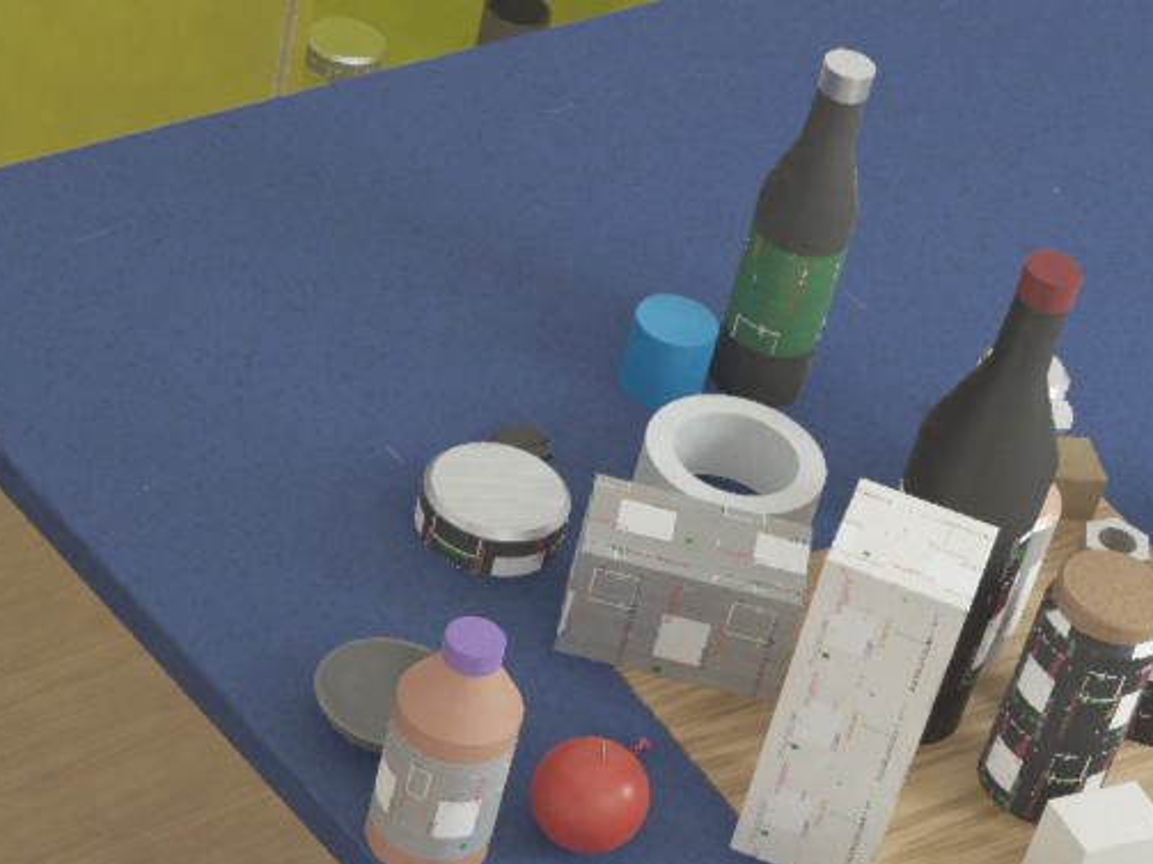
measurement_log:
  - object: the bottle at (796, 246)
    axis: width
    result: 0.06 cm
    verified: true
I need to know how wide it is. 0.06 cm can't be right. It looks like about 0.06 m.
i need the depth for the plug roughly 2 m
